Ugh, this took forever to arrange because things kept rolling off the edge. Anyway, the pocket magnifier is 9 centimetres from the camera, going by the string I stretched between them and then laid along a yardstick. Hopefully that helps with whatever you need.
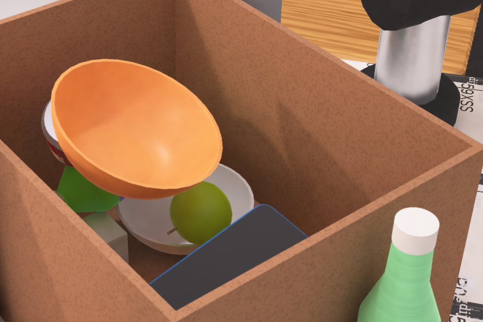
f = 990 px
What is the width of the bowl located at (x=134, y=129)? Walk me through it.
Distance from the camera ≈ 82.6 cm
Edges: (52, 91), (213, 171)
Apparent size = √((213 - 52)² + (171 - 91)²) = 180 px
True size = distance from the camera × apparent size / focal length = 82.6 × 180 / 990 = 15.0 cm
